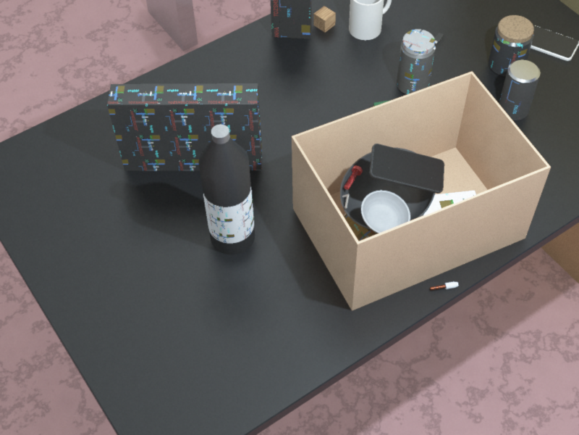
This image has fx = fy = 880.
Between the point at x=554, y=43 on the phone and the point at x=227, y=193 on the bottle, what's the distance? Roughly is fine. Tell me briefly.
Around 93 cm.
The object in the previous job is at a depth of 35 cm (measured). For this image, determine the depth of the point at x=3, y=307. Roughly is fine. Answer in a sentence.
The depth is 261 cm.
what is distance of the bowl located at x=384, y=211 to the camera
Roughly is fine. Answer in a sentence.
I'd say 159 cm.
